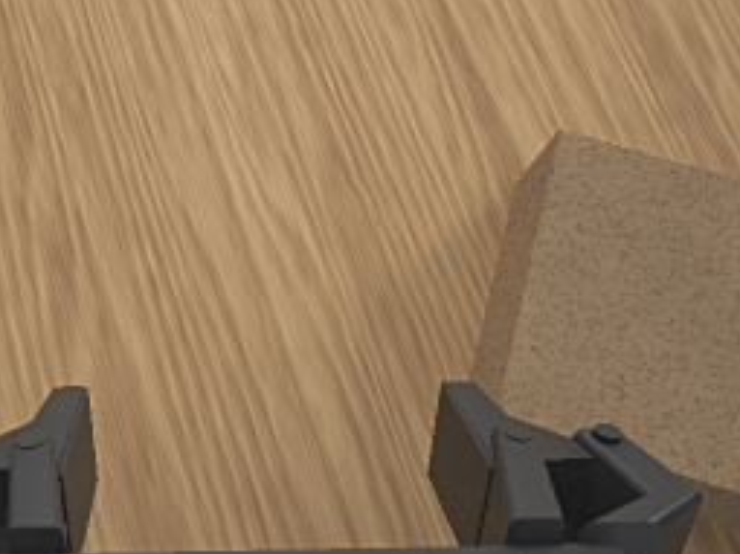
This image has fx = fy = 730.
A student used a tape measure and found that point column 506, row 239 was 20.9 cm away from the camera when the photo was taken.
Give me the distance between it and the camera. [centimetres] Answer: 20.9 cm.
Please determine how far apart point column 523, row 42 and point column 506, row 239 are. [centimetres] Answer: ~6.7 cm.
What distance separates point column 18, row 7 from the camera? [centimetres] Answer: ~21.2 cm.
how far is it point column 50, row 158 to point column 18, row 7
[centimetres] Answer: ~5.1 cm.
